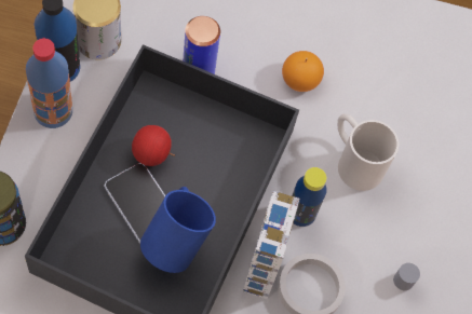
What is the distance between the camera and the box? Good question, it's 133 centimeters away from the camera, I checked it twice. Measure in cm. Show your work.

Distance from the camera ≈ 133.0 cm, as given
No estimate is needed, so the answer is 133.0 cm.
